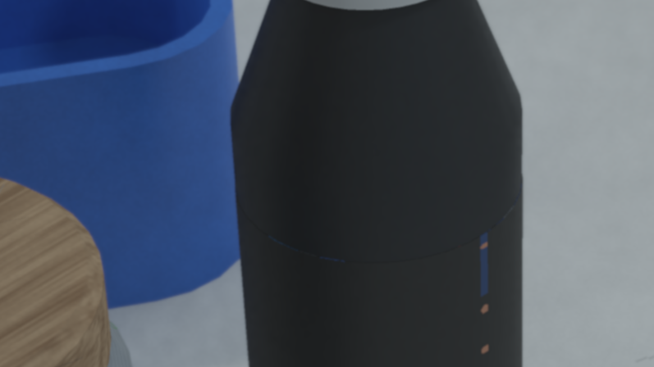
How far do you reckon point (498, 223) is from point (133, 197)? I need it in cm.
Around 11.8 cm.
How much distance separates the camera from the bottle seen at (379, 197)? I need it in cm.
Around 36.8 cm.
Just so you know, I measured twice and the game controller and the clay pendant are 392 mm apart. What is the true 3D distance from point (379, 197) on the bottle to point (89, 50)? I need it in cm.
Around 21.3 cm.
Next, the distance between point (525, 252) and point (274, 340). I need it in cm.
Around 12.2 cm.
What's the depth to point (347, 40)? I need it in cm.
Around 36.2 cm.
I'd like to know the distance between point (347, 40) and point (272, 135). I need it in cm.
Around 2 cm.
